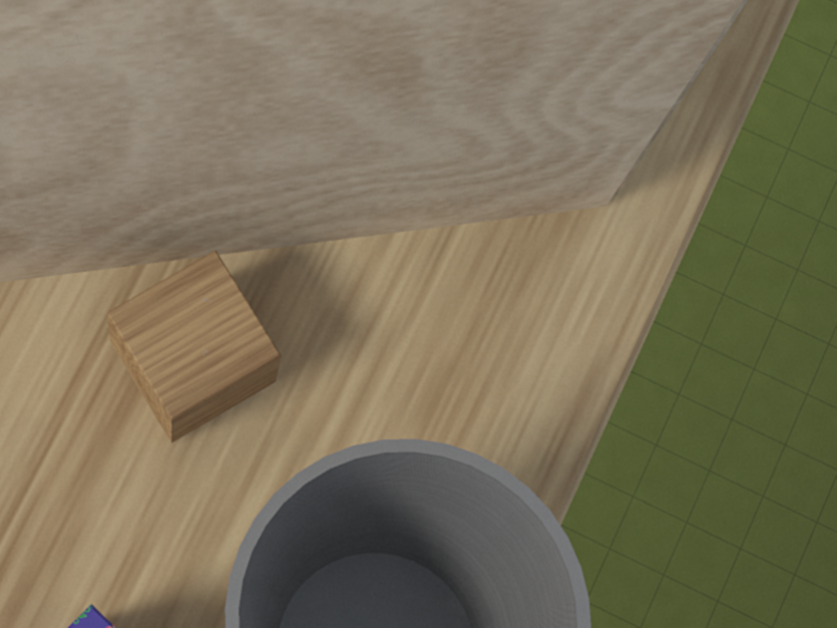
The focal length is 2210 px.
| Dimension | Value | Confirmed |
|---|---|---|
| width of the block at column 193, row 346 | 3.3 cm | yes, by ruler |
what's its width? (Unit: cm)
3.3 cm
